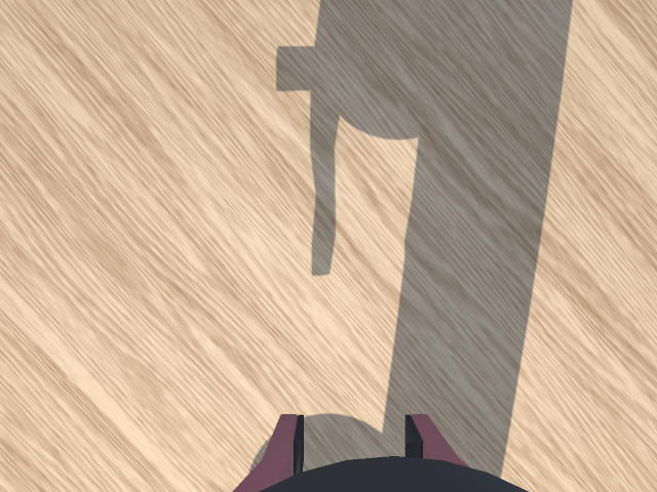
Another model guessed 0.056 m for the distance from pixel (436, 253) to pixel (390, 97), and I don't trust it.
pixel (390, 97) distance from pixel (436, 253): 0.086 m.
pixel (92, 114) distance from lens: 0.197 m.
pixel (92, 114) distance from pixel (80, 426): 0.166 m.
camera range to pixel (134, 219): 0.199 m.
